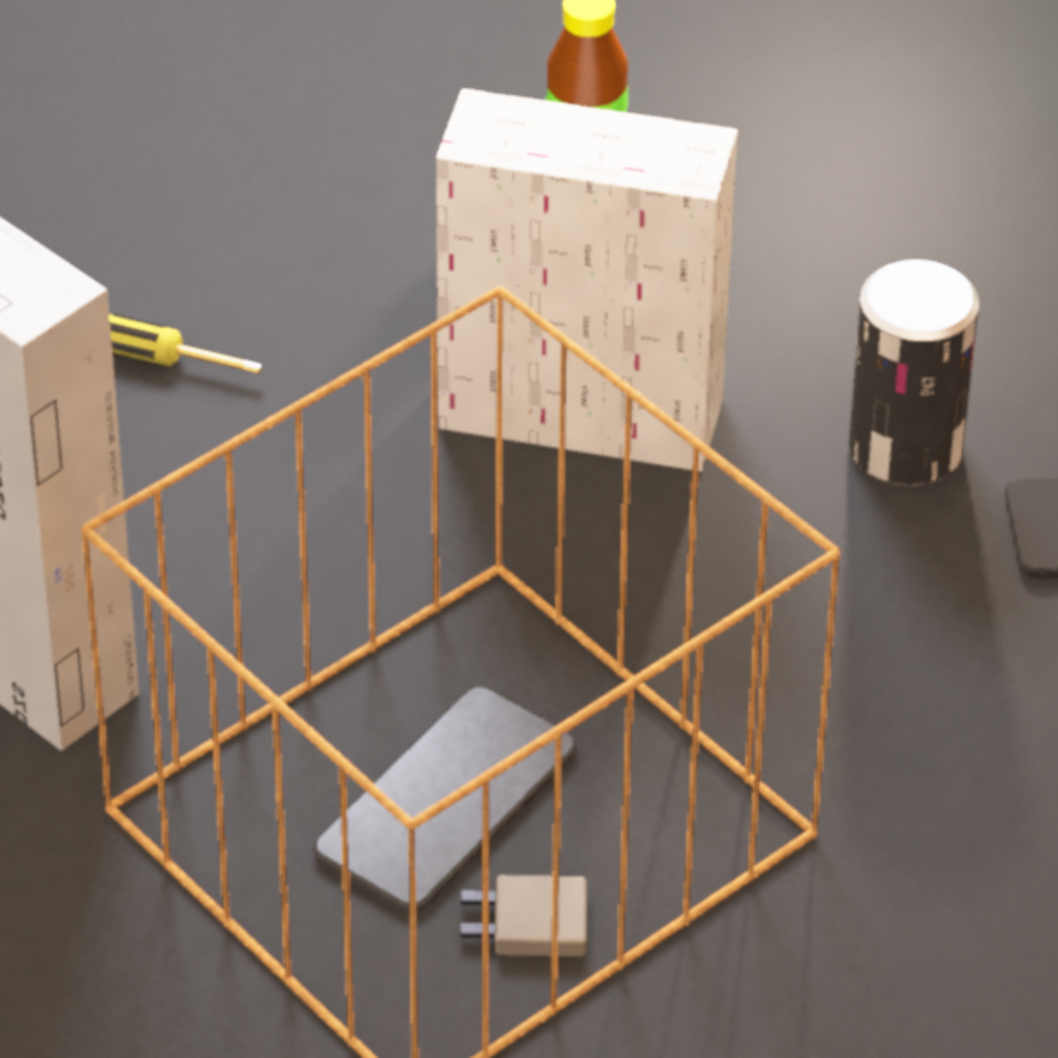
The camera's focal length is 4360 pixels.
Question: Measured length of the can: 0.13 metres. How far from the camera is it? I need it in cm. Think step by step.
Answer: Physical size ≈ 13.0 cm (given)
Edges: (904, 484), (922, 261)
Size in pixels = sqrt((922 - 904)^2 + (484 - 261)^2) = 224 px
Depth = focal length * physical size / size in pixels = 4360 * 13.0 / 224 = 253.0 cm
